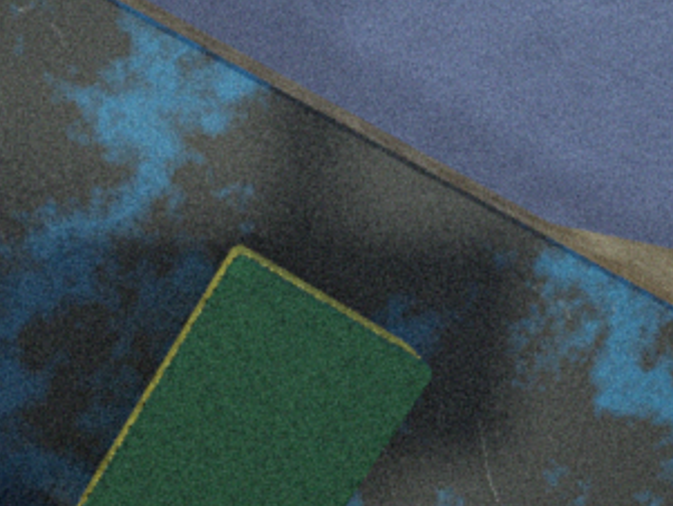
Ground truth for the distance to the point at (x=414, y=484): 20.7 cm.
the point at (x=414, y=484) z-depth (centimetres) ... 20.7
